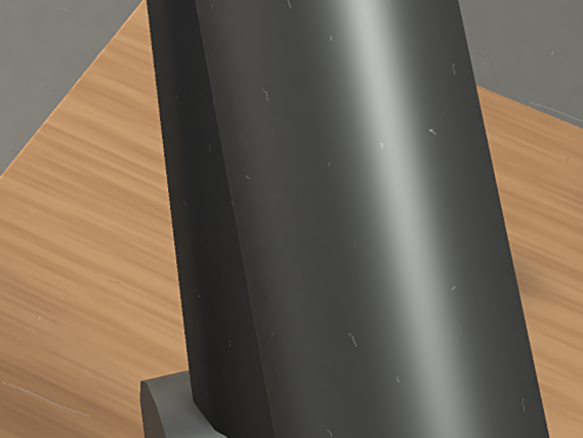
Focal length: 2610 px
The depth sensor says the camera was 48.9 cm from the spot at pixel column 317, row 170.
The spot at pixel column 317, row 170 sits 48.9 cm from the camera.
